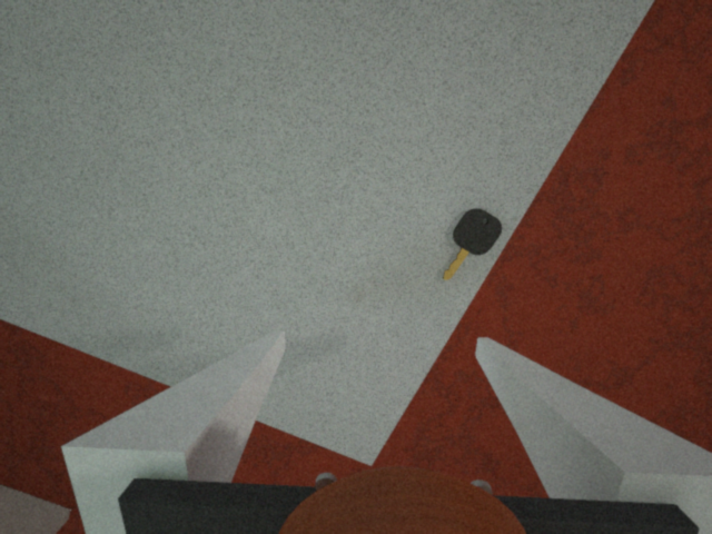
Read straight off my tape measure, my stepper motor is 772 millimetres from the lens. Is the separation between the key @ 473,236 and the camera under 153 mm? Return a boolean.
false
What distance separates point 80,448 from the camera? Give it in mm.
73
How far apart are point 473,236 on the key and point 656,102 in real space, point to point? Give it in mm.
1010
